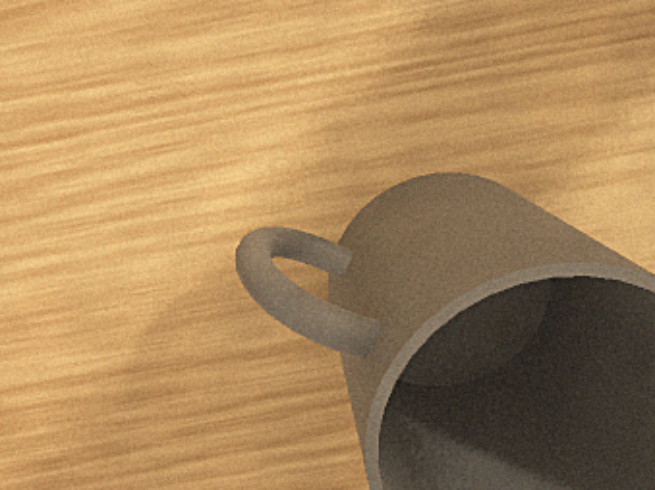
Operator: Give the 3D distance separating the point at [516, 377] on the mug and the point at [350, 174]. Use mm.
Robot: 95 mm.
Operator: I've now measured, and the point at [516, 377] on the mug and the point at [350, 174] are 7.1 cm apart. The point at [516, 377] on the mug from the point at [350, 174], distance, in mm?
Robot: 71 mm.
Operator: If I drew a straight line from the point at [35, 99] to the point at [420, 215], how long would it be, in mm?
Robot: 102 mm.
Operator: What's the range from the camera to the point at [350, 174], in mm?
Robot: 194 mm.
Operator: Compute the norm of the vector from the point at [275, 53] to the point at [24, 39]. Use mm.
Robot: 63 mm.
